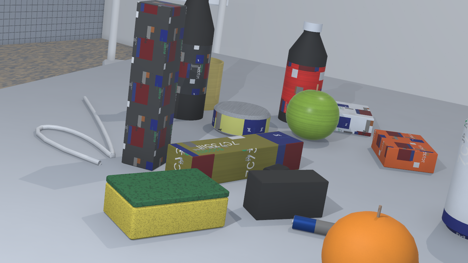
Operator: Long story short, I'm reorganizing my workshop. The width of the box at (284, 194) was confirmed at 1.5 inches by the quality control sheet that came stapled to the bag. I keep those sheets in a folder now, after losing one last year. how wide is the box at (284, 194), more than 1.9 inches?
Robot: No
